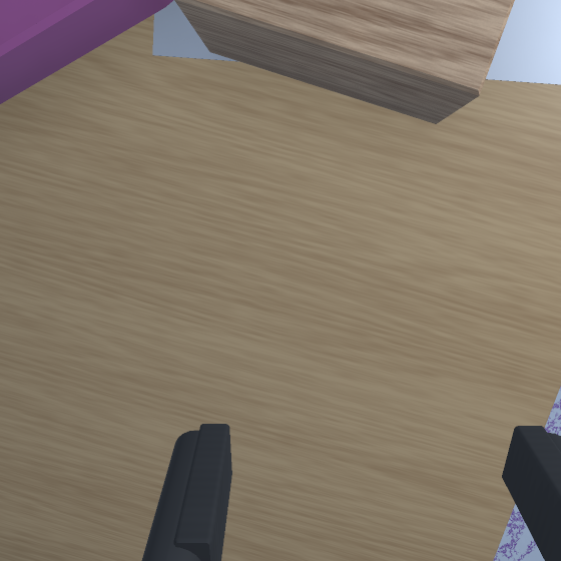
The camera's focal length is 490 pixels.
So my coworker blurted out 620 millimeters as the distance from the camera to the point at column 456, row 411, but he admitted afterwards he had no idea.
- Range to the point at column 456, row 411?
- Approx. 279 millimeters.
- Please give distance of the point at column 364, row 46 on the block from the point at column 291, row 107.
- Approx. 78 millimeters.
